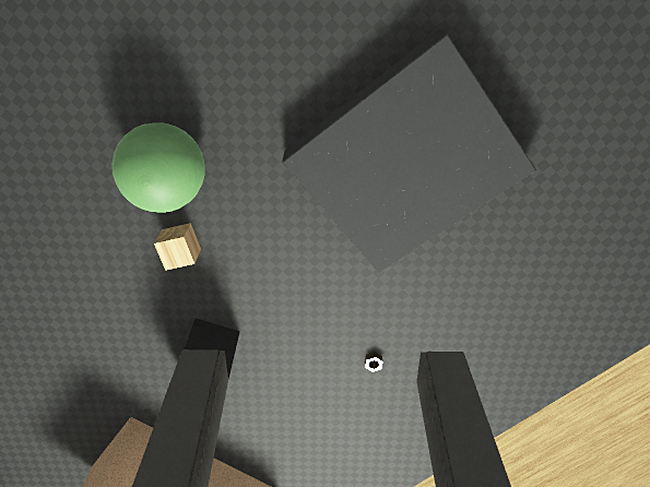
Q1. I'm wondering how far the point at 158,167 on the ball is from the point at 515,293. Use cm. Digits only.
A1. 32.7

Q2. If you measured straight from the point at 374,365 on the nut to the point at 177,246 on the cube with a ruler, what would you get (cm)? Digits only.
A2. 22.3

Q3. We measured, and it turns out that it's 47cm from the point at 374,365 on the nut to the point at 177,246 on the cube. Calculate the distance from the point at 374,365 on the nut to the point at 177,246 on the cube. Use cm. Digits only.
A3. 47

